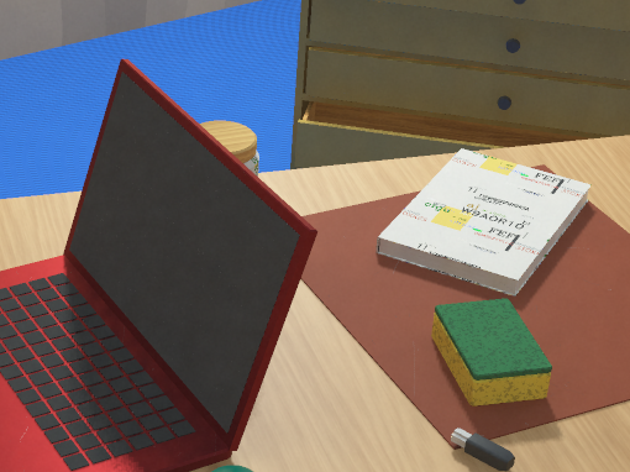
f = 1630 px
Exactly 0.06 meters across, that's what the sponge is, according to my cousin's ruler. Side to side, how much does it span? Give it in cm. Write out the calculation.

True span = 6.0 cm (given)
Answer: 6.0 cm
